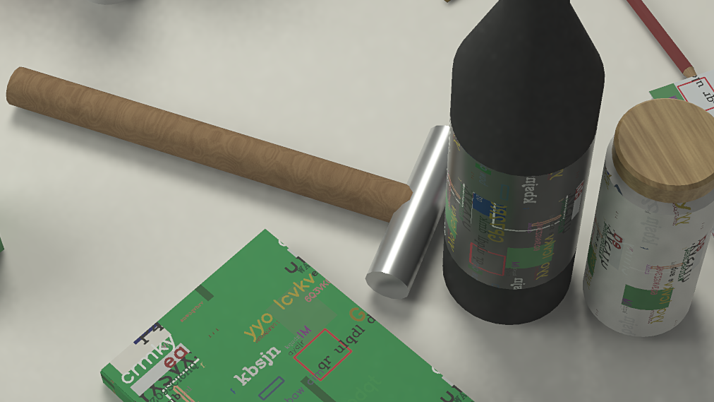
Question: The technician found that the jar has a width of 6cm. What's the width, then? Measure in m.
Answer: 0.06

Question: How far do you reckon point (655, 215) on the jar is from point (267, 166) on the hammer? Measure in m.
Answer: 0.249

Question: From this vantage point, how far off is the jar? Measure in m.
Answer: 0.803

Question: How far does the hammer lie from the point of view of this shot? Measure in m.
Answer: 0.946

